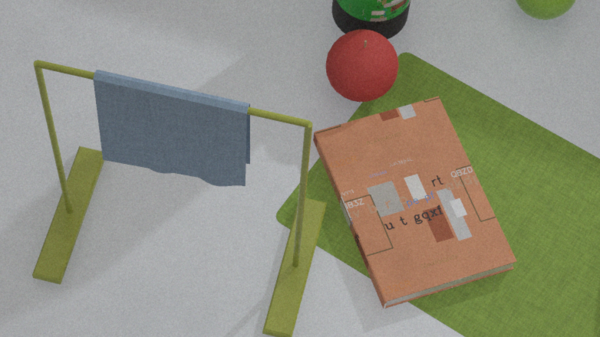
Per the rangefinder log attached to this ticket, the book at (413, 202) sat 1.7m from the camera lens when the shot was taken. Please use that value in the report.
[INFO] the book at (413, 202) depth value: 1.7m.
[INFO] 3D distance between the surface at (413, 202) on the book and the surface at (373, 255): 0.09m.
